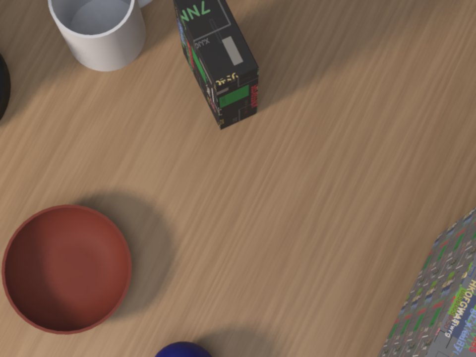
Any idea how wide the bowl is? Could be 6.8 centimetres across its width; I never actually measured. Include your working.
Depth: about 99.6 cm
Opposite edges: (7, 298), (125, 240)
Size in the image = sqrt((125 - 7)^2 + (298 - 240)^2) = 131 px
Focal length: about 1030 px
Actual size = depth * size in the image / focal length = 99.6 * 131 / 1030 = 12.7 cm
